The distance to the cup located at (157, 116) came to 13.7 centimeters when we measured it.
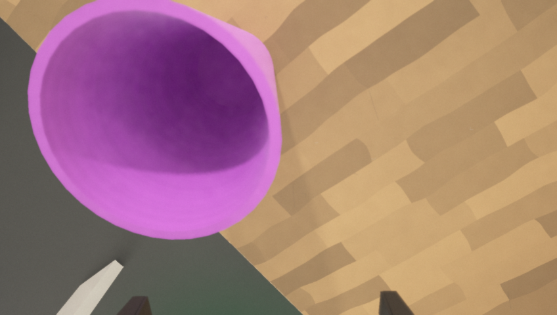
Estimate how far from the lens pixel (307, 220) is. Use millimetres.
Around 223 mm

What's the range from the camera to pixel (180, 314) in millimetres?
Around 1294 mm

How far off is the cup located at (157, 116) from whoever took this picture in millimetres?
137 mm

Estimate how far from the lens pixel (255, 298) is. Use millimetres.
Around 1235 mm

